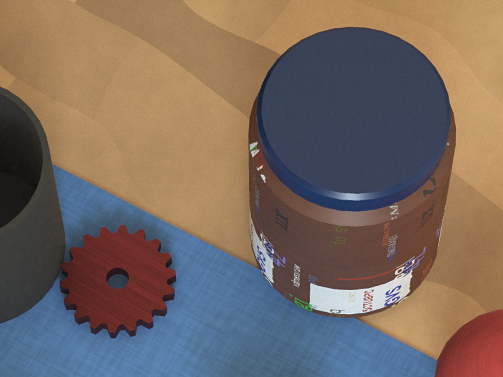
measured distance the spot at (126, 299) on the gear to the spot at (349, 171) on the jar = 15.3 cm
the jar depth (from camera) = 97.6 cm
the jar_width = 8.5 cm
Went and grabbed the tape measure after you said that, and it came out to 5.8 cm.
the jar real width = 5.8 cm
